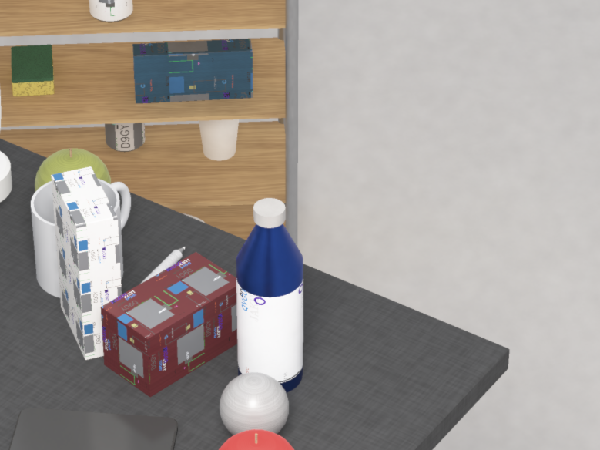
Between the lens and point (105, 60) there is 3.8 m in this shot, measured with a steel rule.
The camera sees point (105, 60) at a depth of 3.8 m.
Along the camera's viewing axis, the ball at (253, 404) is 2.22 m out.
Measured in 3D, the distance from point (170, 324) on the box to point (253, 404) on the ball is 0.13 m.
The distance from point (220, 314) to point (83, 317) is 0.14 m.
